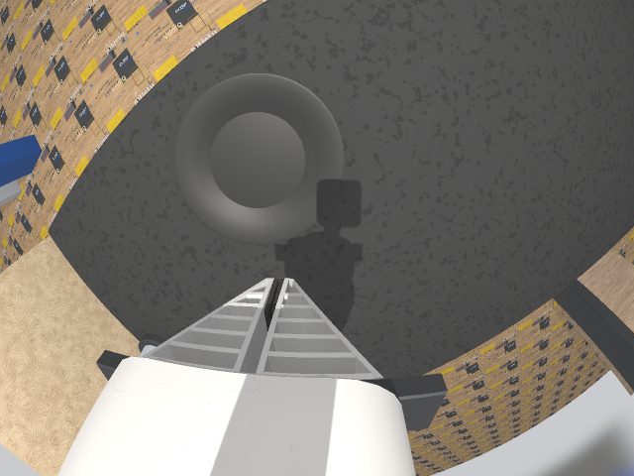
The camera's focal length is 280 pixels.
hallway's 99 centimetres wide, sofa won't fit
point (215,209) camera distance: 34.3 centimetres
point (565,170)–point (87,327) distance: 96 centimetres
